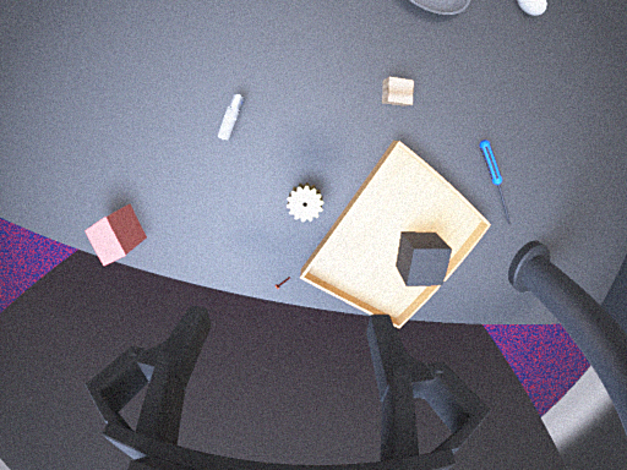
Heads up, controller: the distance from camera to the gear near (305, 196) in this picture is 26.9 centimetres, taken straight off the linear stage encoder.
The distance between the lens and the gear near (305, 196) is 26.9 centimetres.
